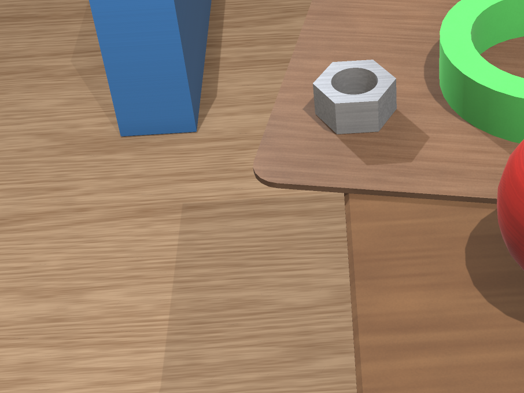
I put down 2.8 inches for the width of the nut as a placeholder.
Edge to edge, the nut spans 1.4 inches.
